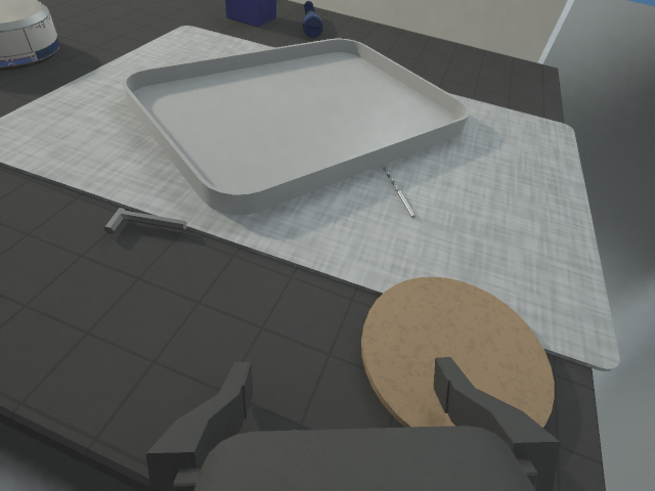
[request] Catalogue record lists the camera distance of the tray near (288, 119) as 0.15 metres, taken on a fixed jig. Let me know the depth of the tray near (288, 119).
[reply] 0.15 metres
